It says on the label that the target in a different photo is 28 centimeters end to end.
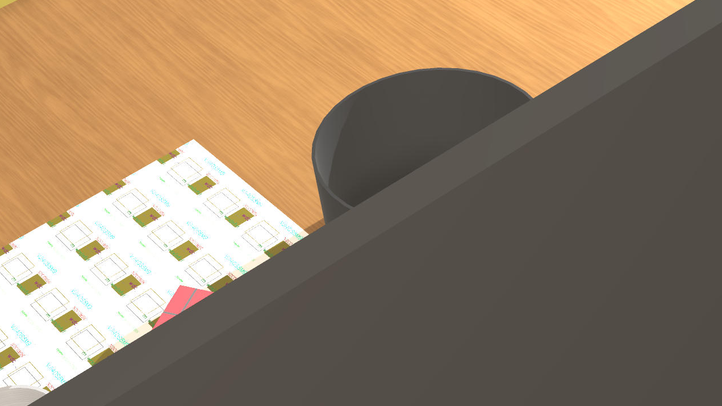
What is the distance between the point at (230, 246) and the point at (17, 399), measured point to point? about 30 centimeters
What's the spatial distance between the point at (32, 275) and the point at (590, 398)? about 74 centimeters
